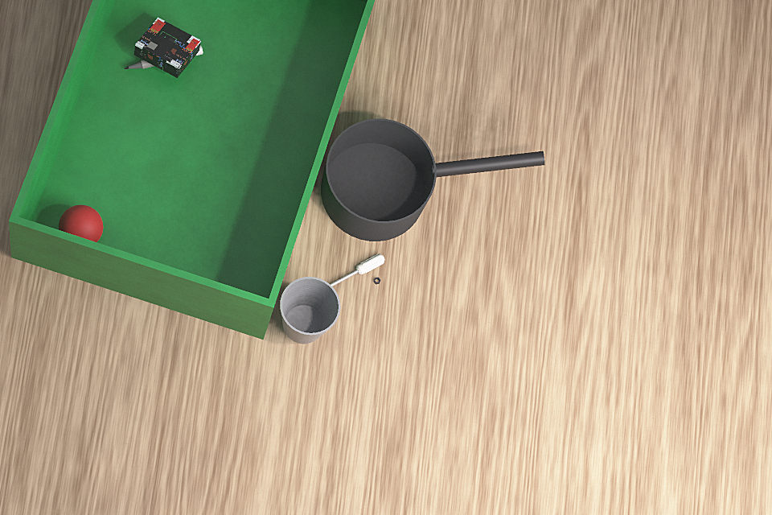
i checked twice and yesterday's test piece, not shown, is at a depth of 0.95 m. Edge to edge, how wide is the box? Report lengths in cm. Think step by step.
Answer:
Distance ≈ 334.8 cm
Opposite edges: (143, 34), (190, 60)
Apparent span = √((190 − 143)² + (60 − 34)²) = 54 px
Focal length ≈ 2160 px
Actual span = distance × apparent span ÷ focal length = 334.8 × 54 ÷ 2160 = 8.4 cm
